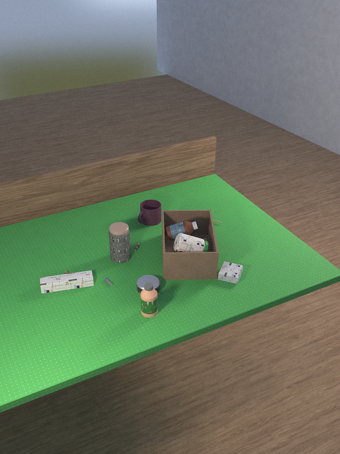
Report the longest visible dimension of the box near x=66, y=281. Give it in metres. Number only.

0.18

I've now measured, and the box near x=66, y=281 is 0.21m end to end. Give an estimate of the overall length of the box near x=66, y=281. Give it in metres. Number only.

0.21

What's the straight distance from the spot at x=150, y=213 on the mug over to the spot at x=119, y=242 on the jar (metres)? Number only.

0.33

